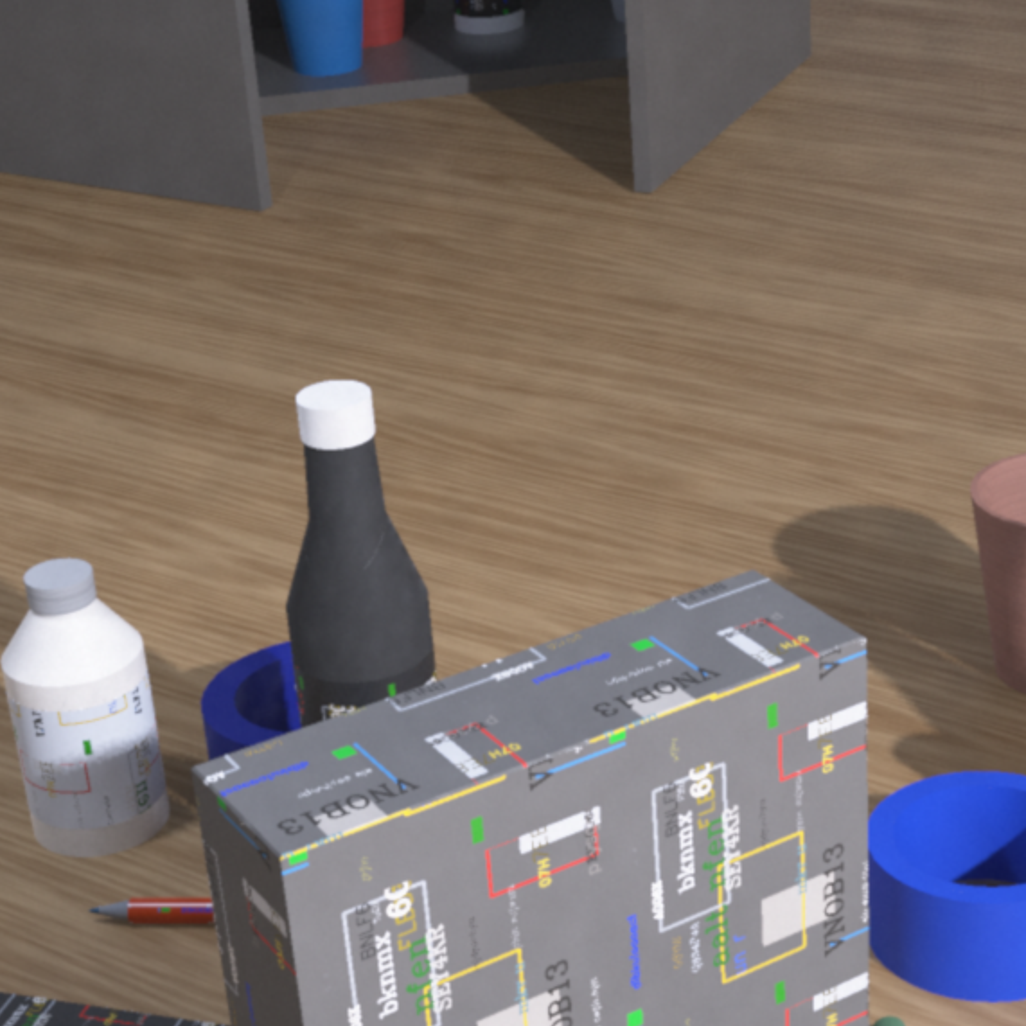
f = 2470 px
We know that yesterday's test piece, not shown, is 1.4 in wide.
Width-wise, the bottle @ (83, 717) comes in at 2.4 in.
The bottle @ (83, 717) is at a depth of 43 in.
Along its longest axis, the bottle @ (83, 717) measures 5.4 in.
